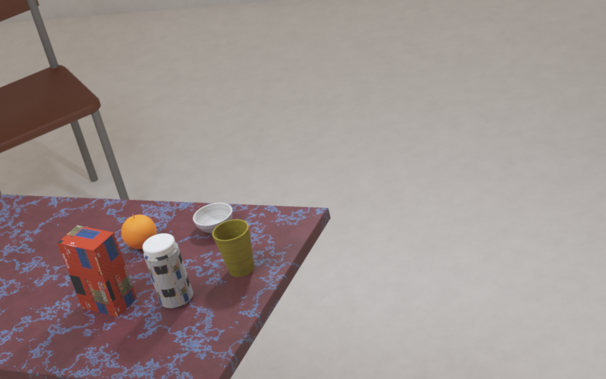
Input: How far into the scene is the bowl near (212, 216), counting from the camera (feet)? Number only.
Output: 9.2
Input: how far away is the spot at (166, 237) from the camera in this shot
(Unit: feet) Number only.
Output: 8.2
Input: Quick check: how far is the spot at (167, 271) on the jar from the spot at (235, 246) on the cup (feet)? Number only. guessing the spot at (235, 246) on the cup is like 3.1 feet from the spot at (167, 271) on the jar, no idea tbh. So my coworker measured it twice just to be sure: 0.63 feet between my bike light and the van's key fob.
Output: 0.5
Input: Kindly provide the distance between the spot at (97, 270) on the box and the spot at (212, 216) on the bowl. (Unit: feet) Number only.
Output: 1.2
